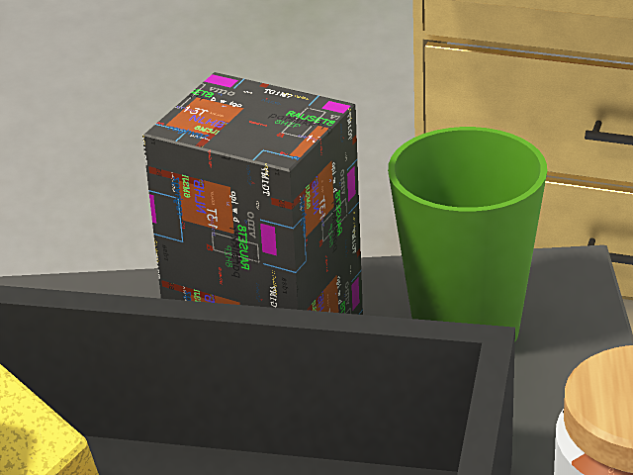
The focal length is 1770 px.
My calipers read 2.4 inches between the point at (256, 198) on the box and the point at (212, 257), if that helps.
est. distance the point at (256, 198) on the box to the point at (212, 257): 2.4 inches
